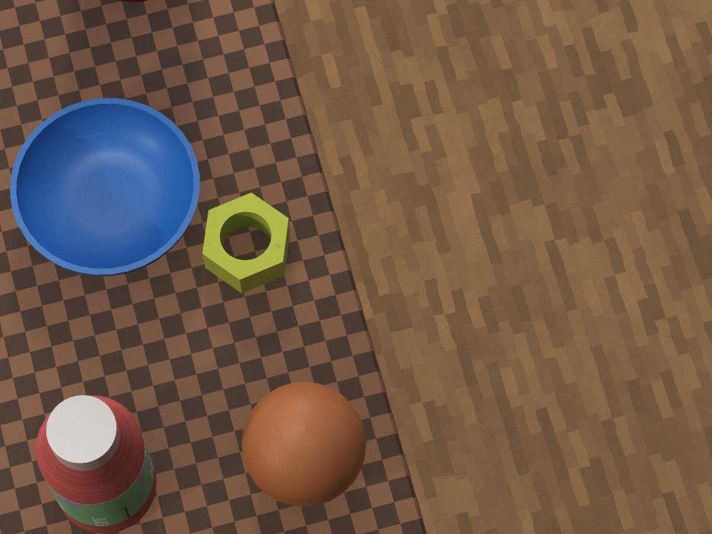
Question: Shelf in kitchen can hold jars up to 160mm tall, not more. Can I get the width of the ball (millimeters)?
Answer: 55mm

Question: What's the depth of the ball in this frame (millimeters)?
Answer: 1000mm

